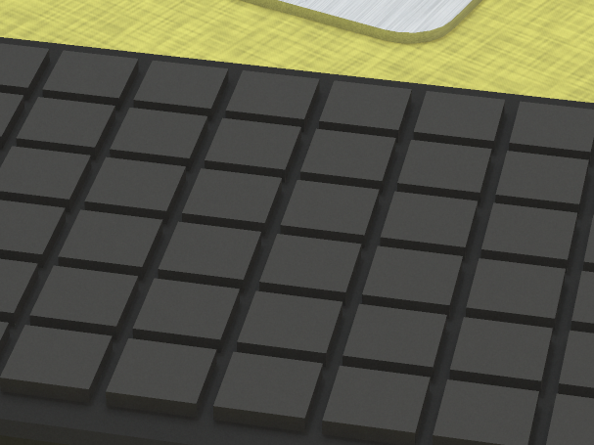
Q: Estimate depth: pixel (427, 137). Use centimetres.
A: About 55.2 centimetres
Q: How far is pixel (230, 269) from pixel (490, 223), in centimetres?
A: About 5.1 centimetres
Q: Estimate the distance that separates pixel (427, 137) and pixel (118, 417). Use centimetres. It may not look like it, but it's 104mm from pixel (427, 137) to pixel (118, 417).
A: 10.4 centimetres
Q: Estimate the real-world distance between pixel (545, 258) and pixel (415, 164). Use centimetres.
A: About 3.8 centimetres
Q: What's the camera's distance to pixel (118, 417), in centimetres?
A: About 47.5 centimetres
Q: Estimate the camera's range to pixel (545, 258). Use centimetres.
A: About 51.2 centimetres
